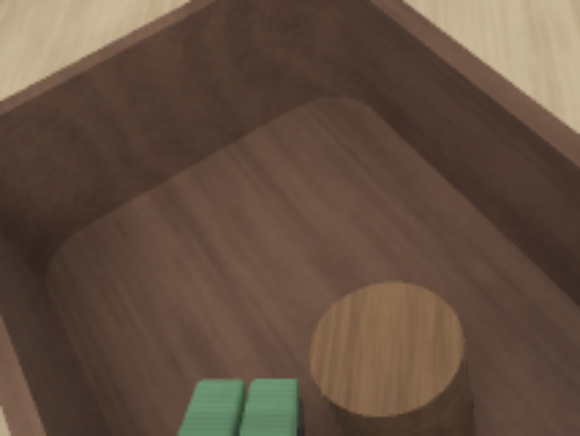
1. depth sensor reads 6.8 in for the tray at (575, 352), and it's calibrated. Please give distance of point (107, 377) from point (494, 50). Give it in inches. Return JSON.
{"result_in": 6.3}
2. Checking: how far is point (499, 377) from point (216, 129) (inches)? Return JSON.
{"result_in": 4.8}
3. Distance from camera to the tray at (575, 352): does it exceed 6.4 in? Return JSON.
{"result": true}
